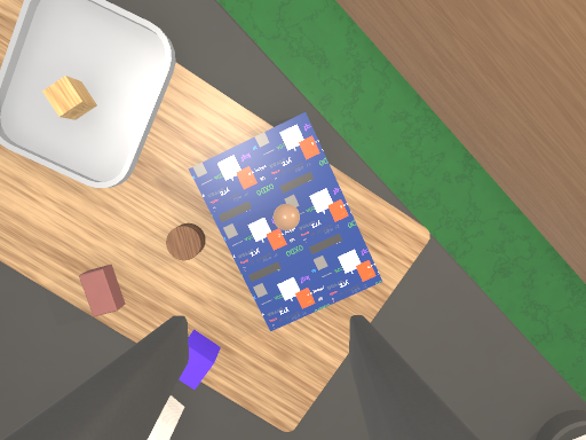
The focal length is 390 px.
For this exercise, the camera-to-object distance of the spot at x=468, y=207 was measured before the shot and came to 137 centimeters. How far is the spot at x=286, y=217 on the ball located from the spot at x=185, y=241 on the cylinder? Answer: 13 centimeters.
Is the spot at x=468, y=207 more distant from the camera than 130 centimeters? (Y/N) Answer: Y.
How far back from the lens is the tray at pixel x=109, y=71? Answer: 45 centimeters.
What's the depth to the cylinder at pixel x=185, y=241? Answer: 45 centimeters.
